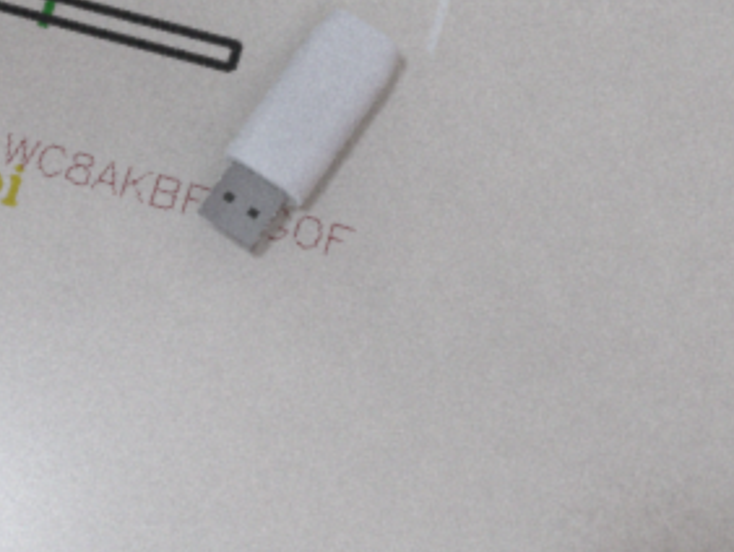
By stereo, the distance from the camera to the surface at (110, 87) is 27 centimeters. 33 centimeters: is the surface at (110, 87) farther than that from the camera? nope
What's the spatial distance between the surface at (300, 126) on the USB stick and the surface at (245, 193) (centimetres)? 2 centimeters
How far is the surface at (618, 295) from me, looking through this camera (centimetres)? 27 centimeters
